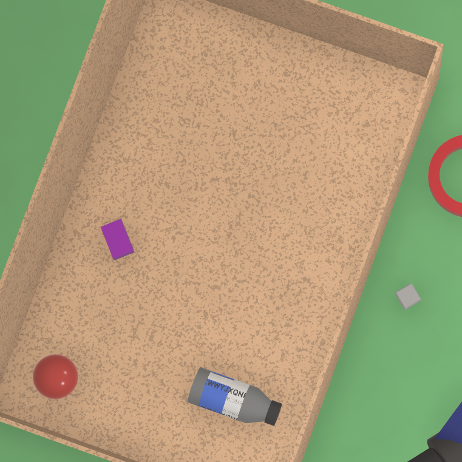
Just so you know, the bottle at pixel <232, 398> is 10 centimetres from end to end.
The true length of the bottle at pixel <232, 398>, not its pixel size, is 10 centimetres.
